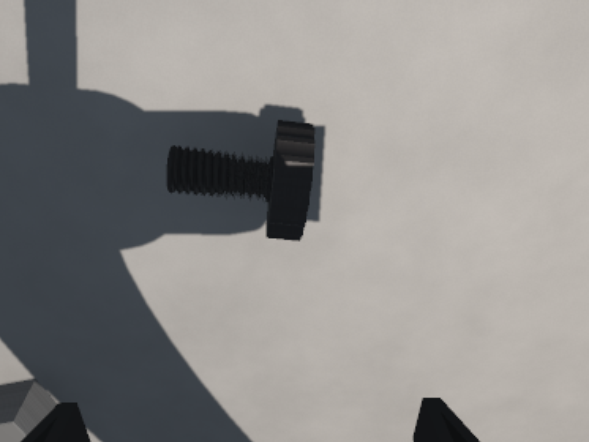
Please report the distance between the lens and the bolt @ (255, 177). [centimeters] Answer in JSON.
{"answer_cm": 19.7}
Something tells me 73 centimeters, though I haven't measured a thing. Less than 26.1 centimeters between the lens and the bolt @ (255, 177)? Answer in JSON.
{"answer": true}
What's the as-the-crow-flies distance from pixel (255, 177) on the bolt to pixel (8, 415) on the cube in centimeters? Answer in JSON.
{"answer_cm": 21.9}
